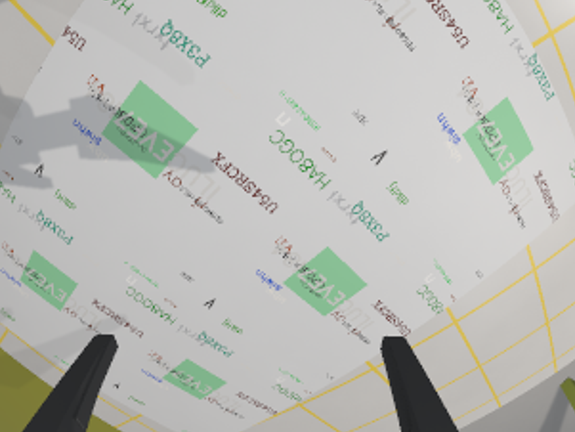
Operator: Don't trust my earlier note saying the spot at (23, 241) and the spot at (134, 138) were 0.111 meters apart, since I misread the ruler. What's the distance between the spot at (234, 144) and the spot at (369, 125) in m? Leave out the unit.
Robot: 0.05
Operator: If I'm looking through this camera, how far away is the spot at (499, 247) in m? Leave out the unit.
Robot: 0.154
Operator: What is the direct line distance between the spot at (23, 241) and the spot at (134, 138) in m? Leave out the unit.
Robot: 0.083
